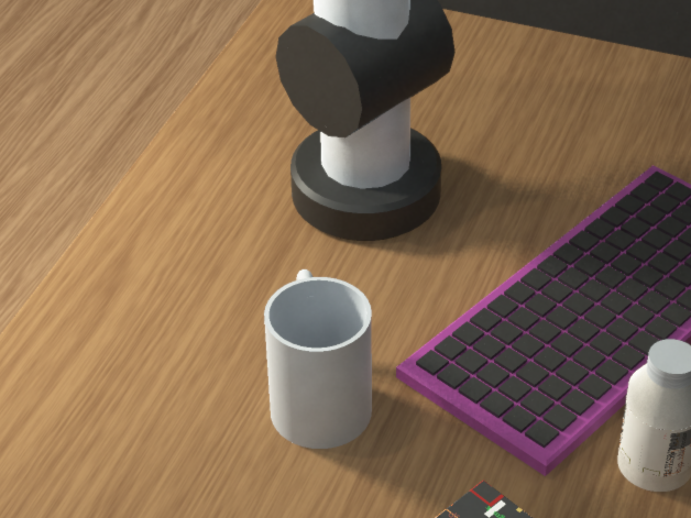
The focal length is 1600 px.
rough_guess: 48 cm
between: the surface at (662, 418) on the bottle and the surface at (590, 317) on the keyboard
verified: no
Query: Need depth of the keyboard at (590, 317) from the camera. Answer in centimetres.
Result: Roughly 113 cm.
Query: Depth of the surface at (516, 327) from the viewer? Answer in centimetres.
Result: Roughly 112 cm.
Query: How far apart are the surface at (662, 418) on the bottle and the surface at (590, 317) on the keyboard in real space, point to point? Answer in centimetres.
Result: Roughly 15 cm.
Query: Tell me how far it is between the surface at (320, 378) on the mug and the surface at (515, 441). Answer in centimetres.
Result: Roughly 14 cm.
